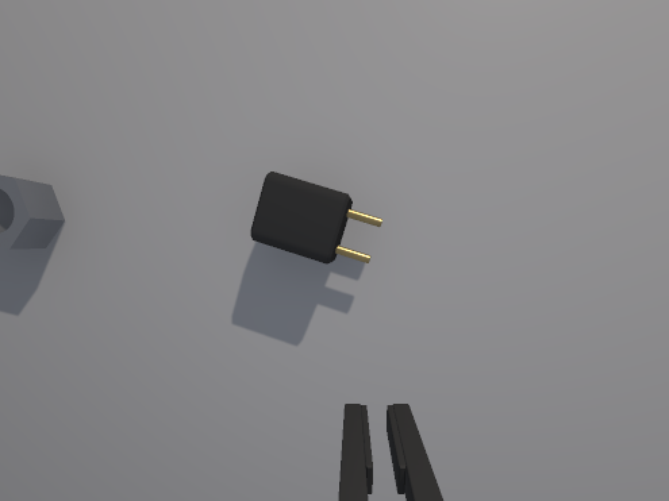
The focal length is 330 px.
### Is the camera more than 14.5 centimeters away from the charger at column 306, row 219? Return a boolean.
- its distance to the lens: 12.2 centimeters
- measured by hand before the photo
False

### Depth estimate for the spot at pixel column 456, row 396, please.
13.4 centimeters

